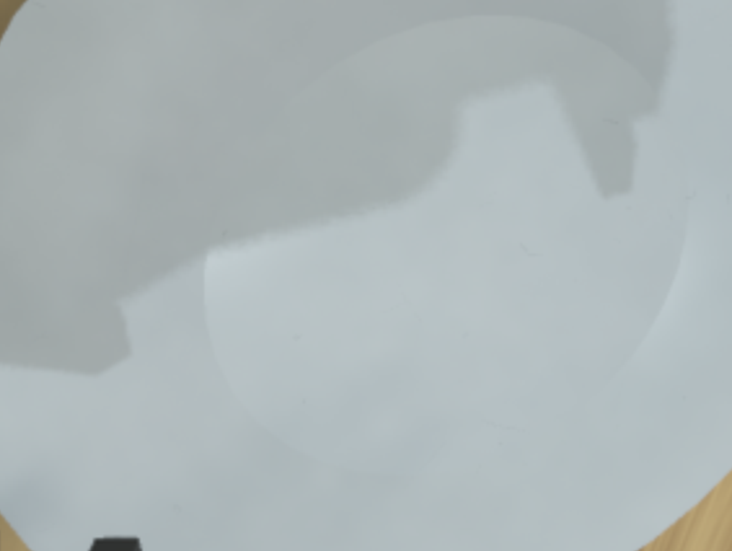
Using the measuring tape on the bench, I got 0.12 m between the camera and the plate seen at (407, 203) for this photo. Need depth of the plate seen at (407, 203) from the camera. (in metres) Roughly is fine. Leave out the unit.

0.12

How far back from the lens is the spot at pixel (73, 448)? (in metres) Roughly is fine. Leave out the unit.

0.12

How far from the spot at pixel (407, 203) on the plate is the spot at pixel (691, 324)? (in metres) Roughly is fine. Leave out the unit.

0.06

